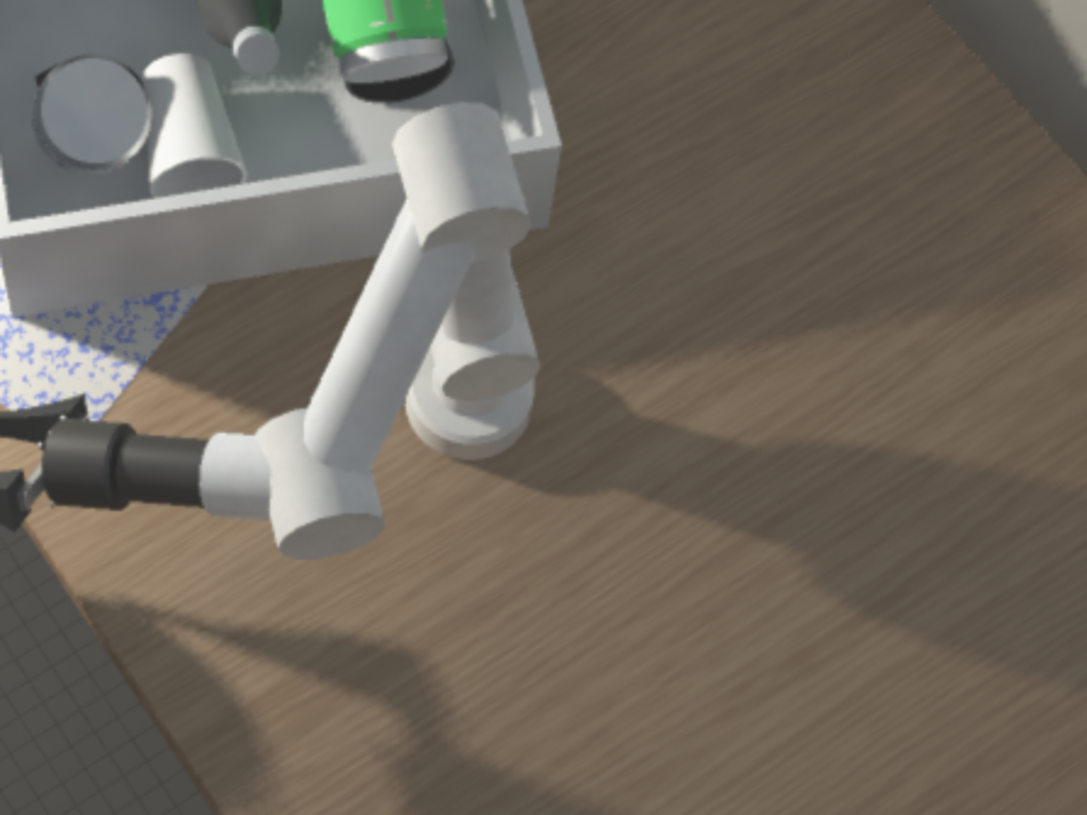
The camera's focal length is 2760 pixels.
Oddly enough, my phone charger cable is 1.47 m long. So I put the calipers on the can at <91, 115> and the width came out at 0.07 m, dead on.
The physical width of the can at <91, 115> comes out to 0.07 m.
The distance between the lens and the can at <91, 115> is 1.63 m.
